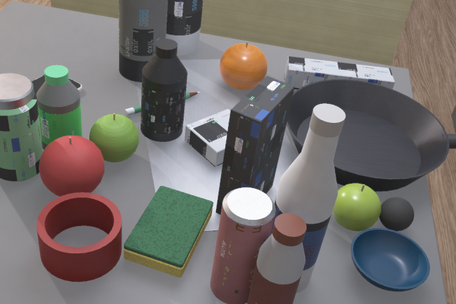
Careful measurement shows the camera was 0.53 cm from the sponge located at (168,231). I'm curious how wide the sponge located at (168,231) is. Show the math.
0.53 cm can't be right, so I'll go by the picture.
Distance from the camera ≈ 68.9 cm
Endpoints: (140, 216), (197, 244)
Size in the image = √((197 − 140)² + (244 − 216)²) = 64 px
Focal length ≈ 590 px
Actual size = distance from the camera × size in the image ÷ focal length = 68.9 × 64 ÷ 590 = 7.5 cm
